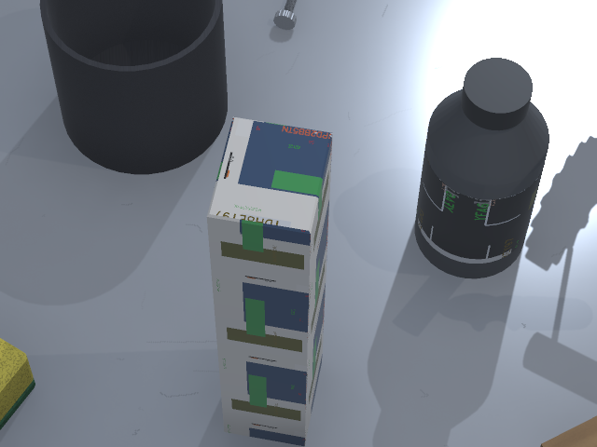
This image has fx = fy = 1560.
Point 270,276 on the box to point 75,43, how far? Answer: 267 mm.
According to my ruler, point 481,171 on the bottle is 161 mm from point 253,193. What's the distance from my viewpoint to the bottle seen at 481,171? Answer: 692 mm.
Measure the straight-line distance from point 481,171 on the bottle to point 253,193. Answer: 161 mm.
